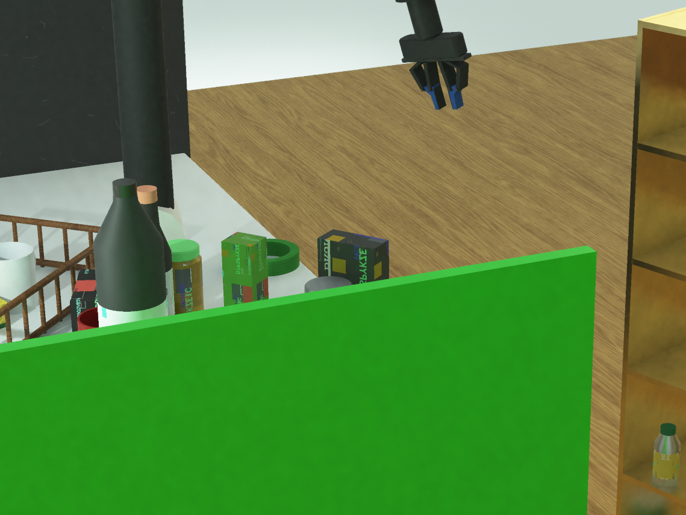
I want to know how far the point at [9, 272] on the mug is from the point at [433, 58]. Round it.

0.7 m

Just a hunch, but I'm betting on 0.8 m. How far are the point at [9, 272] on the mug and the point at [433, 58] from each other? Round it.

0.7 m

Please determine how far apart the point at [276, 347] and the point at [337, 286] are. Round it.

0.5 m

